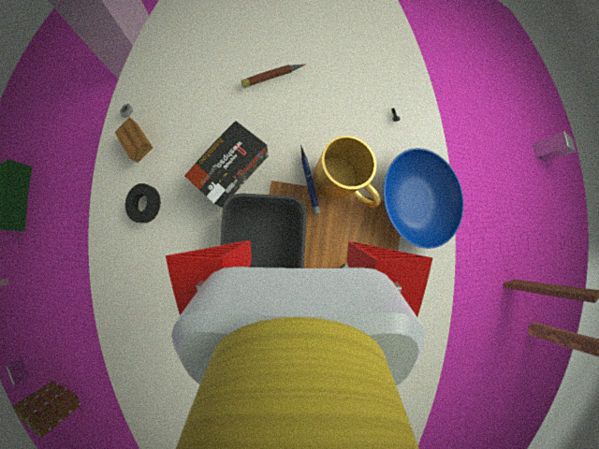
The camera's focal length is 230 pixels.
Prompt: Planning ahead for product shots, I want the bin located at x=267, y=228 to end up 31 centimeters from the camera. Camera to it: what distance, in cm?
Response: 35.7 centimeters.

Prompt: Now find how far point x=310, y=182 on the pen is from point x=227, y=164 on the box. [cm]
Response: 12.9 centimeters.

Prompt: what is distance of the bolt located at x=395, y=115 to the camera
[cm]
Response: 38.4 centimeters.

